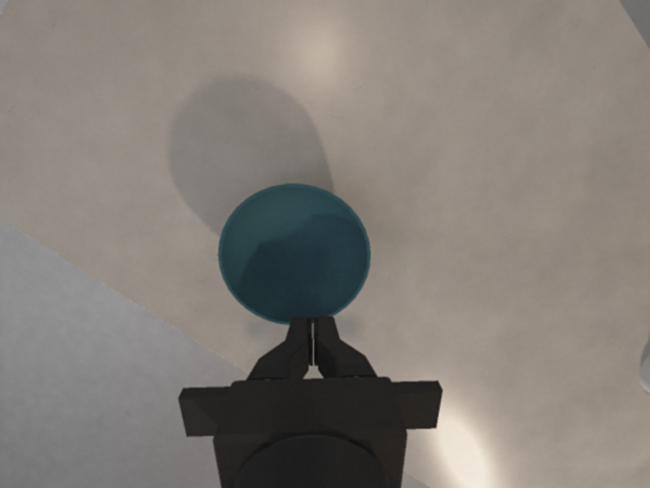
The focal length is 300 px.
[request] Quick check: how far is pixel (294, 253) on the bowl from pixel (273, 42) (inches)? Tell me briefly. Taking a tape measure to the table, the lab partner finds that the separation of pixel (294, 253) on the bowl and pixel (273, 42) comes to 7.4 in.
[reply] 7.4 in
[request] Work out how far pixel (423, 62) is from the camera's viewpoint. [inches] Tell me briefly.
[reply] 10.4 in from the camera.
